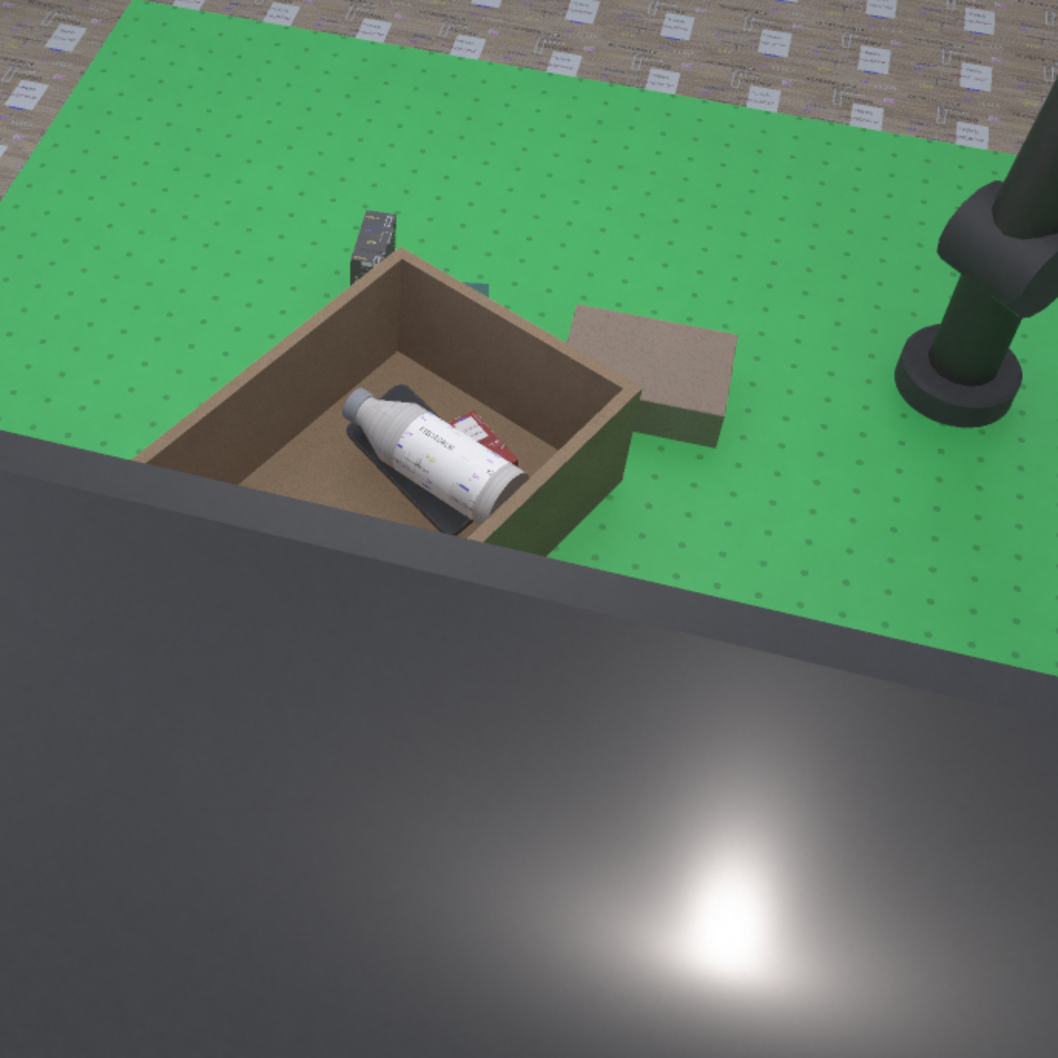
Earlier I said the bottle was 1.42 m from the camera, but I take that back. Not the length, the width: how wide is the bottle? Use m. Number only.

0.05

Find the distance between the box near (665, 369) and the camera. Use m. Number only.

1.45

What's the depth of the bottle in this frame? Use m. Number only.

1.31

